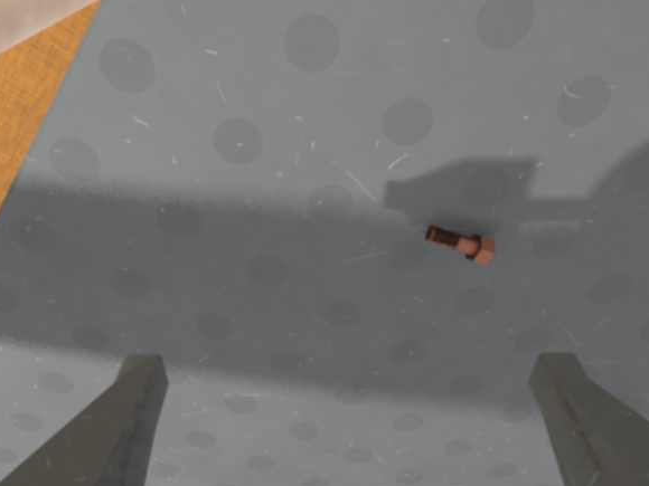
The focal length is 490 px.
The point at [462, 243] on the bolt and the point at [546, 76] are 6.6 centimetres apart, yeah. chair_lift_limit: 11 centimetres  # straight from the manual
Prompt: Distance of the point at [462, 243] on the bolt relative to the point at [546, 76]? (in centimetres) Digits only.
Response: 6.6

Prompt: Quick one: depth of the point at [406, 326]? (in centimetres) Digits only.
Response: 23.2

